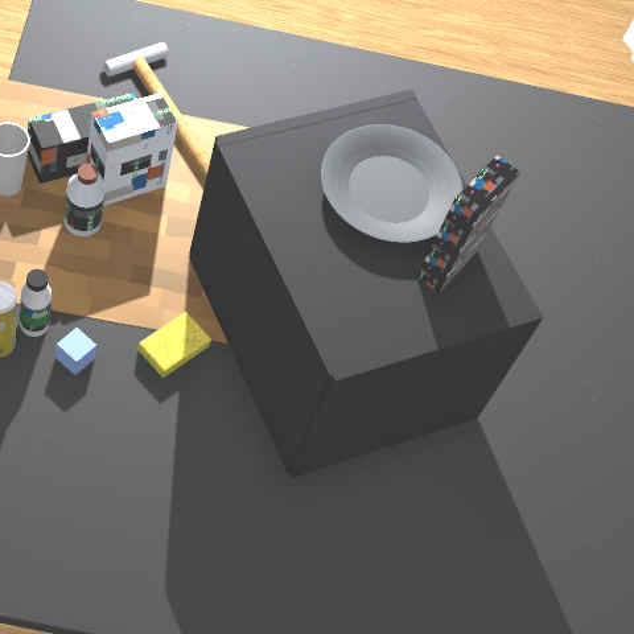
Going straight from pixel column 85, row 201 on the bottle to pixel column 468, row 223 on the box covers 0.6 meters.
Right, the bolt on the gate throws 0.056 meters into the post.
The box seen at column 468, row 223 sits 1.8 meters from the camera.
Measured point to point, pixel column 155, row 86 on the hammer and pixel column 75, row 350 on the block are 0.5 meters apart.
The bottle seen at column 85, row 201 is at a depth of 2.1 meters.
